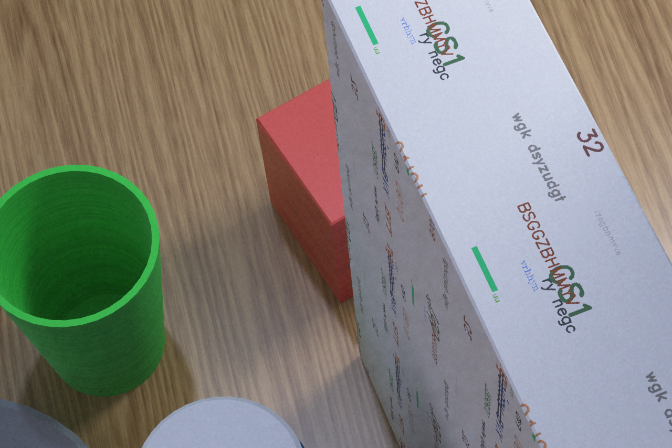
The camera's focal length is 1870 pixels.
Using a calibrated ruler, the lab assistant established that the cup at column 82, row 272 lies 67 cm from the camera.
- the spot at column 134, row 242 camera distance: 64.5 cm
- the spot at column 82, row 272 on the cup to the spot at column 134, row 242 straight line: 3.5 cm
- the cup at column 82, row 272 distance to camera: 67 cm
